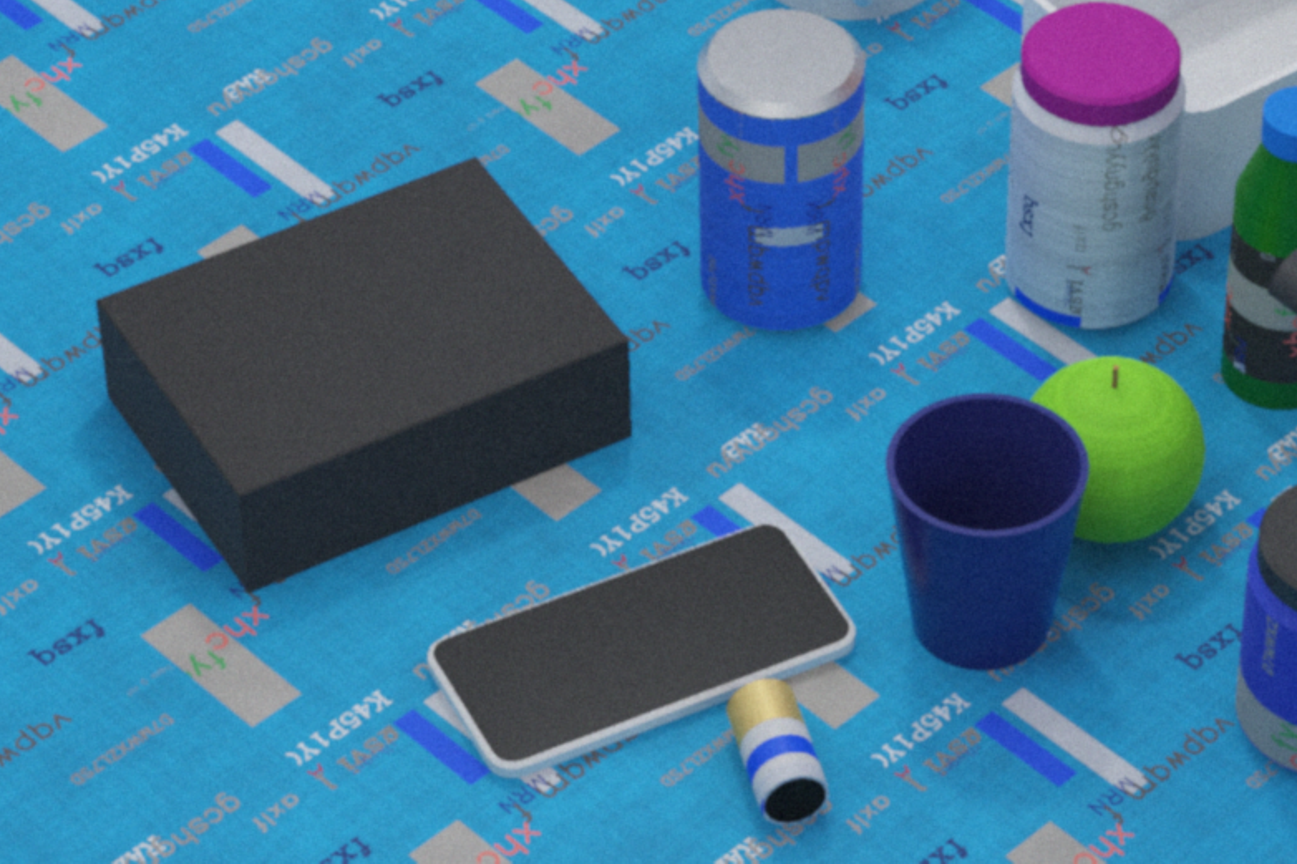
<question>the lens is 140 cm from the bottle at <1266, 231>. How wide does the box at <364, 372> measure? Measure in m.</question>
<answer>About 0.13 metres.</answer>
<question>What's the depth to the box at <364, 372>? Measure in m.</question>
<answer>About 1.39 metres.</answer>
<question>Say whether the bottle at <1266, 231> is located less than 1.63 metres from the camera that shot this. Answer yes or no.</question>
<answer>Yes.</answer>
